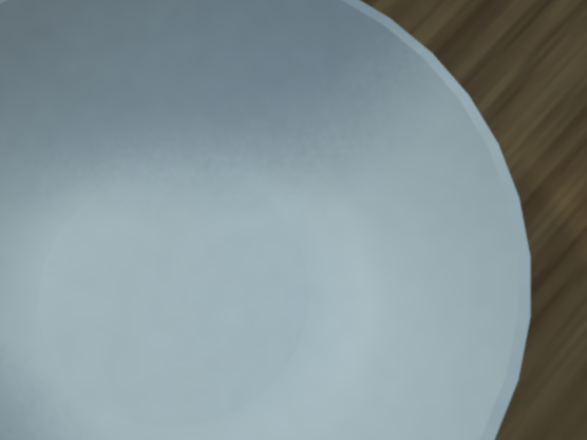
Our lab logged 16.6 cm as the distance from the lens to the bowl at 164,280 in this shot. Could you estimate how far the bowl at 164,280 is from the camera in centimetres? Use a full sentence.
The depth of the bowl at 164,280 is 16.6 cm.
